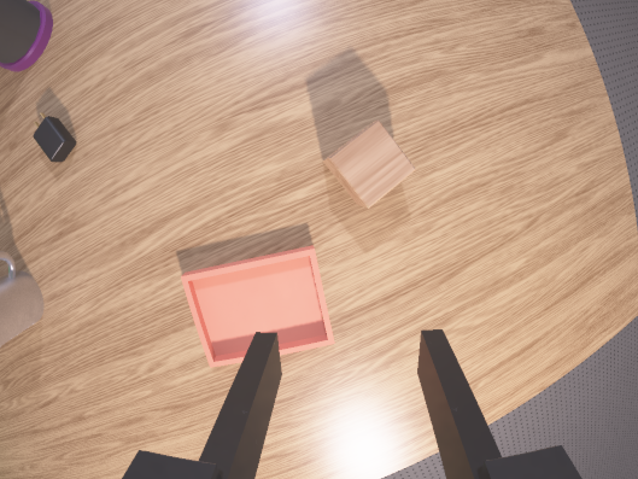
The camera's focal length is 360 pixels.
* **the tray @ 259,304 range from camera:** 368 millimetres
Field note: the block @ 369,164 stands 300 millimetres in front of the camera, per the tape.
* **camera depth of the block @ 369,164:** 300 millimetres
